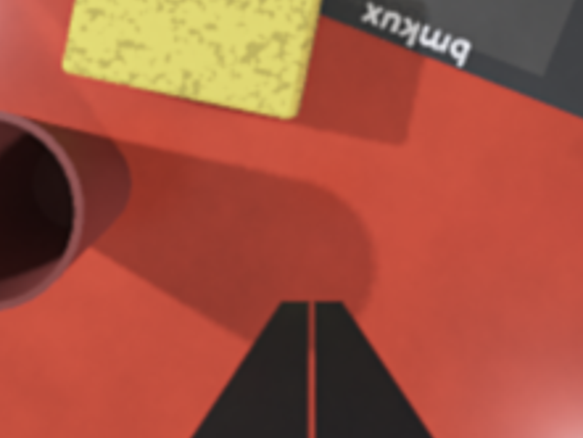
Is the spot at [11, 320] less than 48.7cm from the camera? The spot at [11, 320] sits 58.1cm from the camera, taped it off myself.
no

